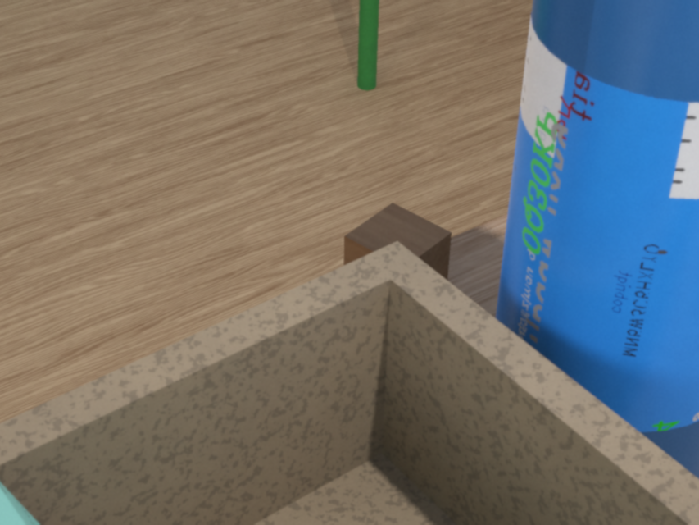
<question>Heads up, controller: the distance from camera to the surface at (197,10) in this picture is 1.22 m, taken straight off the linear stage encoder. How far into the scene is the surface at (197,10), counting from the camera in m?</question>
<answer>1.22 m</answer>
